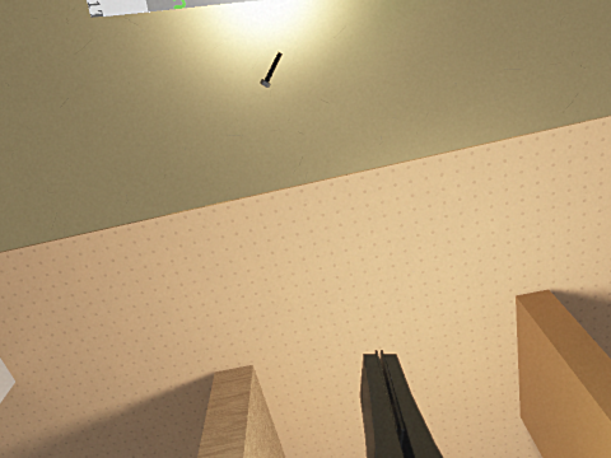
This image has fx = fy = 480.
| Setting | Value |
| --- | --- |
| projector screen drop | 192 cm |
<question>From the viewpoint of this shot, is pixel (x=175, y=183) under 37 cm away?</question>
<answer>no</answer>
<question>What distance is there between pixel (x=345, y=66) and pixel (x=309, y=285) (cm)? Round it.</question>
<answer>110</answer>
